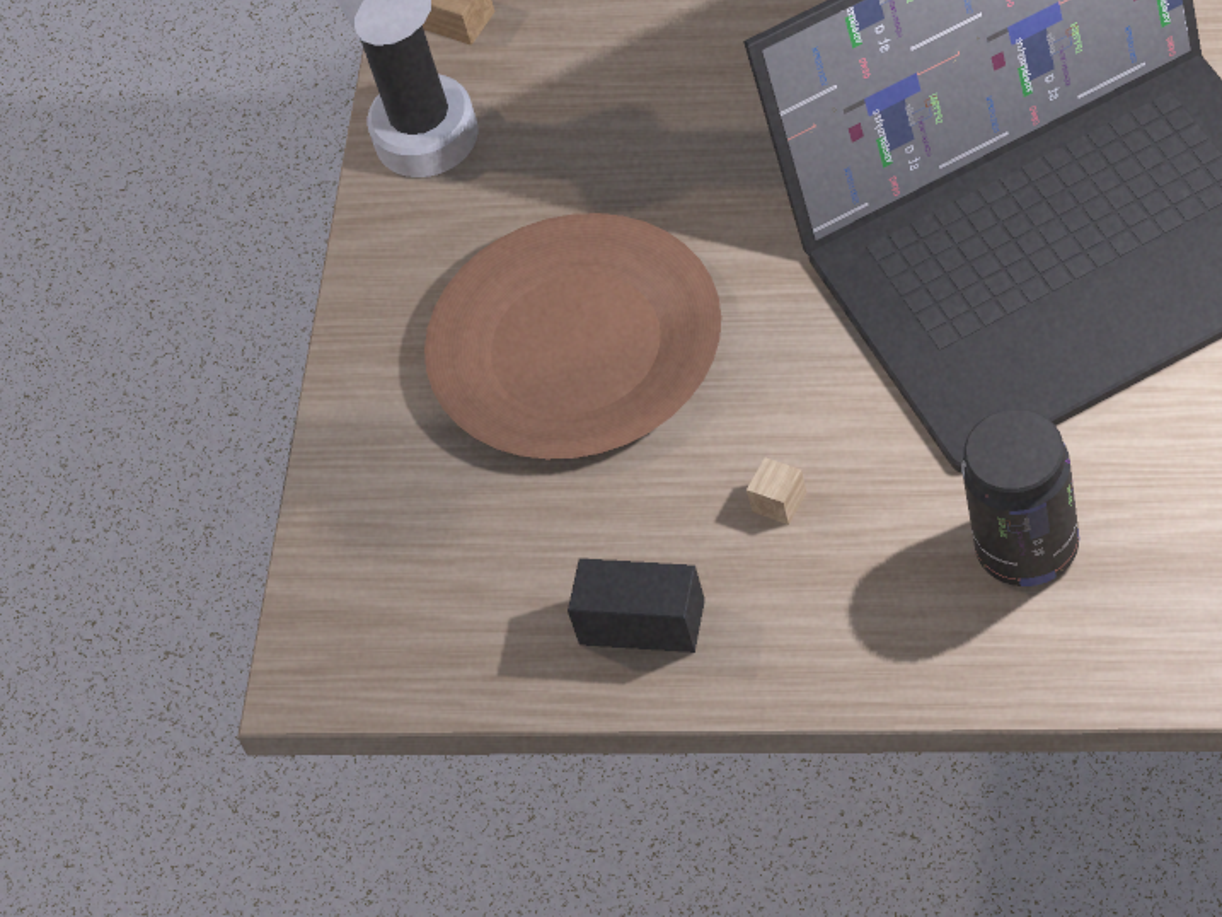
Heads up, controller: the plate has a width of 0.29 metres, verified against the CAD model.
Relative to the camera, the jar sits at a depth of 3.13 metres.
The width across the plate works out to 0.29 metres.
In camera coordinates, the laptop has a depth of 3.52 metres.
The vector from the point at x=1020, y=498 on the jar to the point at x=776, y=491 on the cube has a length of 0.27 metres.
